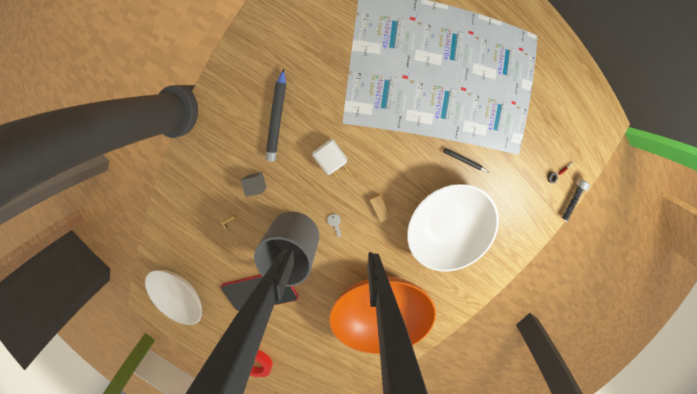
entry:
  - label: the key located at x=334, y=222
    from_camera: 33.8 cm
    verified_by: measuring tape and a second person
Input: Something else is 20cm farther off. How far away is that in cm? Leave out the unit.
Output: 53.8
